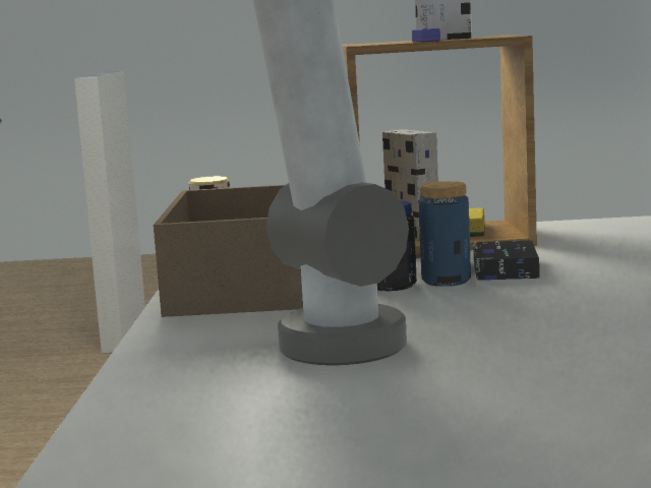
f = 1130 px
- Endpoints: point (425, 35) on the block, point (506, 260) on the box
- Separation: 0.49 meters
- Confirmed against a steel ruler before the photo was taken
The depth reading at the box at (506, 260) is 1.967 meters.
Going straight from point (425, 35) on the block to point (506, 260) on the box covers 0.49 meters.
